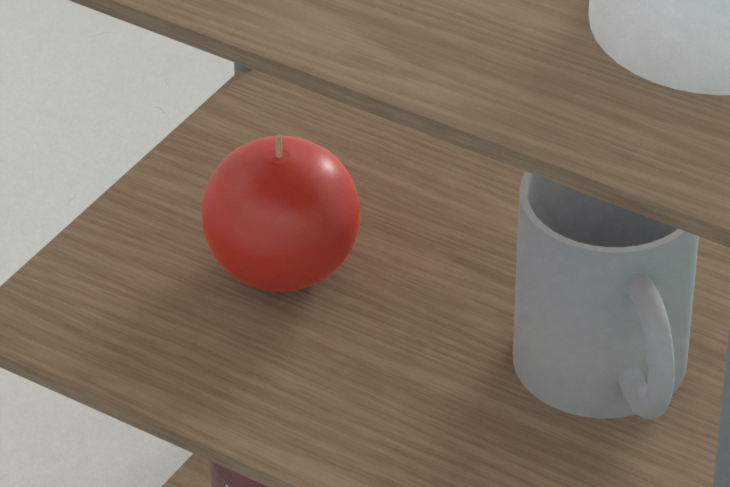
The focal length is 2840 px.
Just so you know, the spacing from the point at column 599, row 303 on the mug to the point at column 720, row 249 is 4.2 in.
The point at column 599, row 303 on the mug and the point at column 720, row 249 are 4.2 in apart.
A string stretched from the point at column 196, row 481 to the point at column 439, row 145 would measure 7.3 in.
